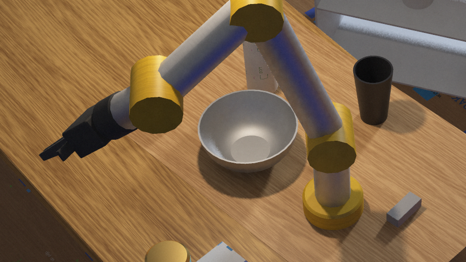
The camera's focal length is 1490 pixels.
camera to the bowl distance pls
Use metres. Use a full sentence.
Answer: Measured from the camera, the bowl is 2.48 m away.
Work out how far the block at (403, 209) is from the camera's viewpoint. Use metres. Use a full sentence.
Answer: The z-distance from the camera to the block at (403, 209) is 2.33 m.
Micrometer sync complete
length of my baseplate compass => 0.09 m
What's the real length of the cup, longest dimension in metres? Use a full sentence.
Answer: The true length of the cup, not its pixel size, is 0.12 m.
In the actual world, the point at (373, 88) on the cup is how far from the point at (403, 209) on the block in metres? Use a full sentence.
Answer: The vector from the point at (373, 88) on the cup to the point at (403, 209) on the block has a length of 0.21 m.
